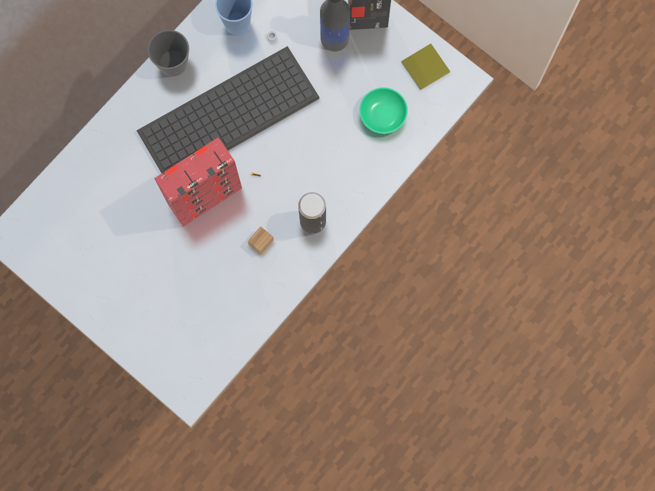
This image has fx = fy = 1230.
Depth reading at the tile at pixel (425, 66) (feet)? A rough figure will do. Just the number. 8
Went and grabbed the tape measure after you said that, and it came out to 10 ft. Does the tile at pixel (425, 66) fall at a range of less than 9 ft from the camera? No.
